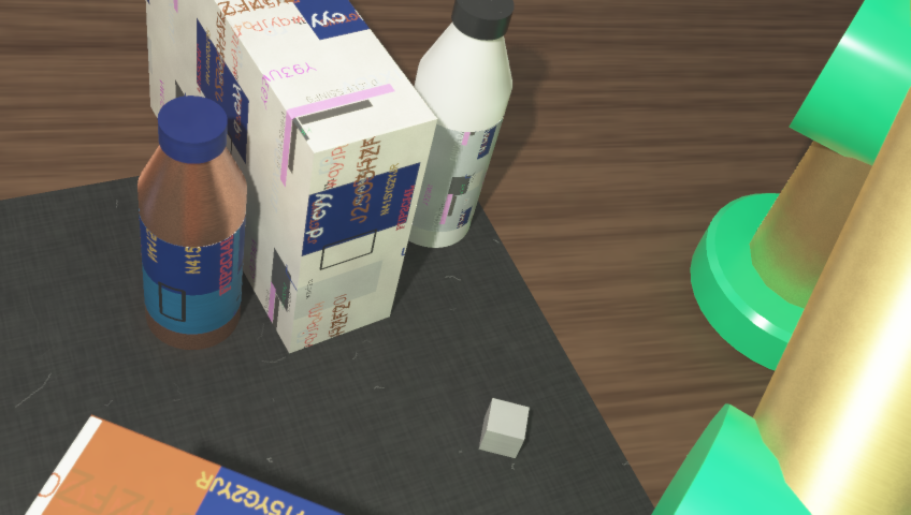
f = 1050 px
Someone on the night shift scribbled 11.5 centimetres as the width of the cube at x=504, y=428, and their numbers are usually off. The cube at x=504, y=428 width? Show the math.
Distance ≈ 54.2 cm
Endpoints: (483, 423), (525, 433)
Apparent span = sqrt((525 - 483)^2 + (433 - 423)^2) = 43 px
Real span = distance * apparent span / focal length = 54.2 * 43 / 1050 = 2.2 cm
